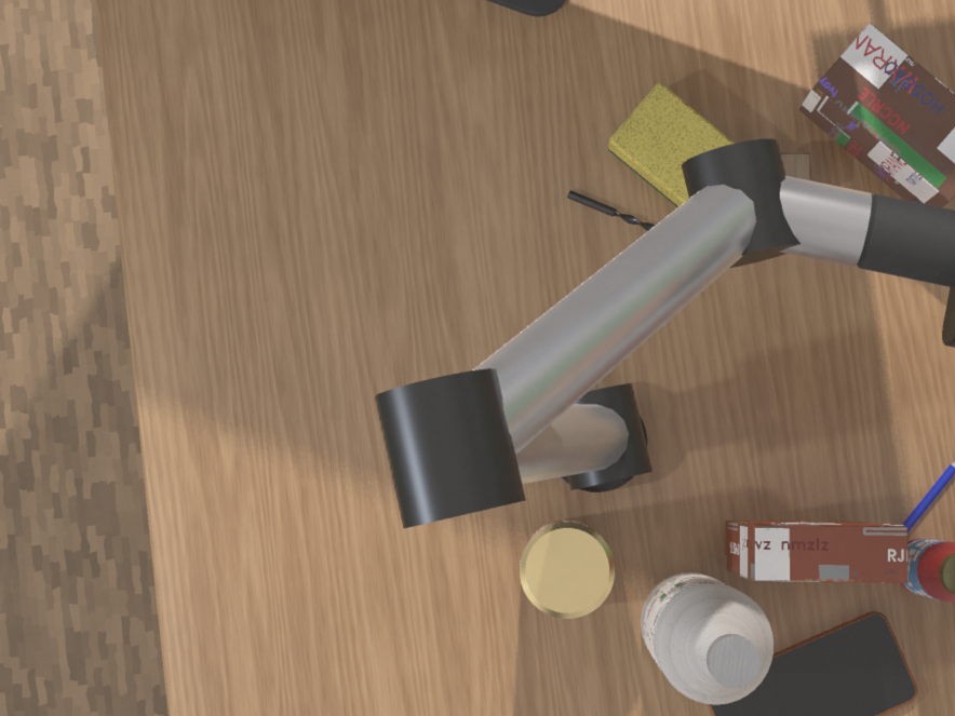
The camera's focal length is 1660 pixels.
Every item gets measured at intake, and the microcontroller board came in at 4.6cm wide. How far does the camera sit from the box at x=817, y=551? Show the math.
Physical span ≈ 3.9 cm
Endpoints: (816, 581), (817, 521)
Apparent span = √((817 − 816)² + (581 − 521)²) = 60 px
Depth = focal length × physical span ÷ apparent span = 1660 × 3.9 ÷ 60 = 107.9 cm
